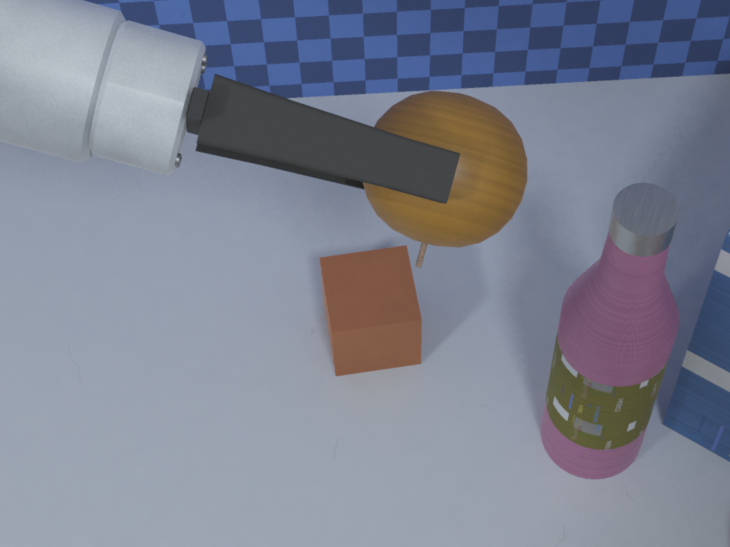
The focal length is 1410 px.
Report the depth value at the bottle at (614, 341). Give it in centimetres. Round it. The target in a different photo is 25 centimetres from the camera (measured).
Roughly 70 centimetres.
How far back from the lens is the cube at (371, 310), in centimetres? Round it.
Somewhere near 83 centimetres.
